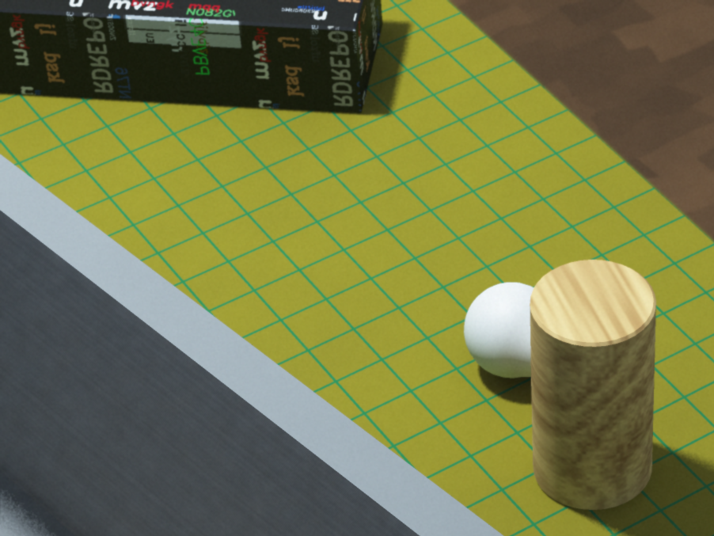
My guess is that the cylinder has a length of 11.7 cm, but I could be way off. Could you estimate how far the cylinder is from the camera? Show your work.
True span ≈ 7.2 cm
Edges: (592, 260), (592, 509)
Span in pixels = 509 - 260 = 249 px
Focal length ≈ 2680 px
Depth = focal length * true span / span in pixels = 2680 * 7.2 / 249 = 77.5 cm
